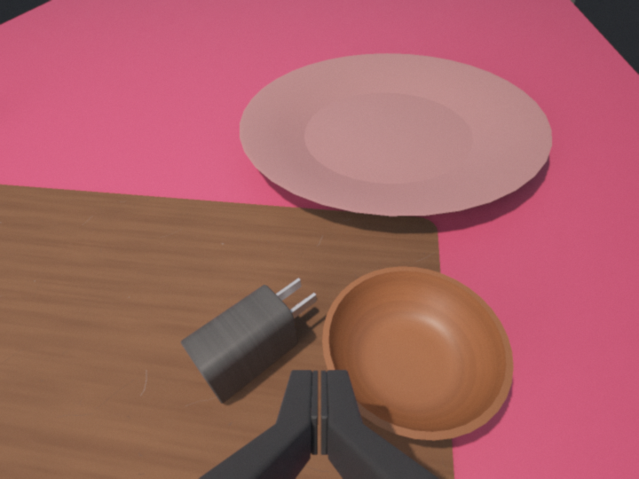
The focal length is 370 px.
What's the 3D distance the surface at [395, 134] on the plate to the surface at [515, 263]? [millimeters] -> Around 153 mm
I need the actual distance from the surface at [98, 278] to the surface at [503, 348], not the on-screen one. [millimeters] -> Around 235 mm
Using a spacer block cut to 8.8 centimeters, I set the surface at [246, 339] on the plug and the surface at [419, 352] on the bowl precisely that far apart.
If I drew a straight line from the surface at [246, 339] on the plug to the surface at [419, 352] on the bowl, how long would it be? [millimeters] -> 88 mm
